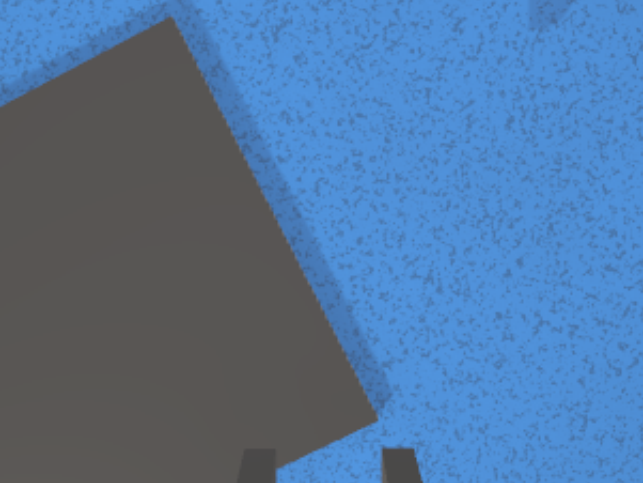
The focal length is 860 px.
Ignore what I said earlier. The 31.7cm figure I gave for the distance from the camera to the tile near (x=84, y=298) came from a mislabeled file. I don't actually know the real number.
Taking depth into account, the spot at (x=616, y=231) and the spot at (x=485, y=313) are 3.2cm apart.
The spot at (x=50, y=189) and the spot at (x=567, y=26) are 11.2cm apart.
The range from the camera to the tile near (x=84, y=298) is 18.2cm.
